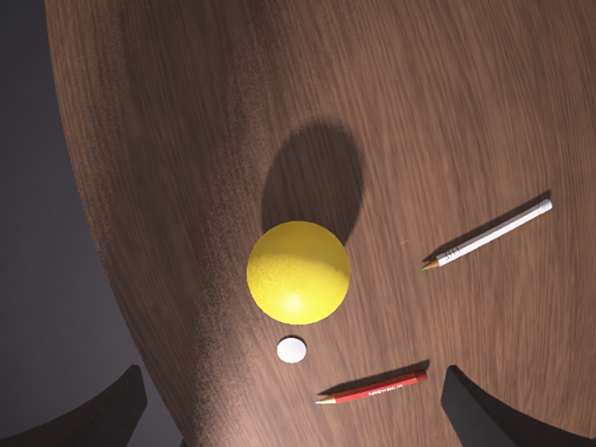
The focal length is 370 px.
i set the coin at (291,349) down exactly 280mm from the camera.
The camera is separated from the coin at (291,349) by 280mm.
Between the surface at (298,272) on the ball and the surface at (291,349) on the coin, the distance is 106mm.
